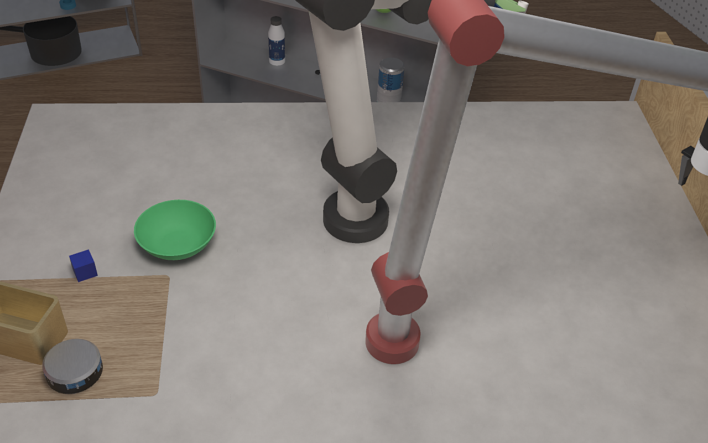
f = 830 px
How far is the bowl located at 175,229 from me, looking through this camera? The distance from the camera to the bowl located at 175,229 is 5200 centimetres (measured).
I think there's been a mix-up: it looks like 152 centimetres, not 5200 centimetres.
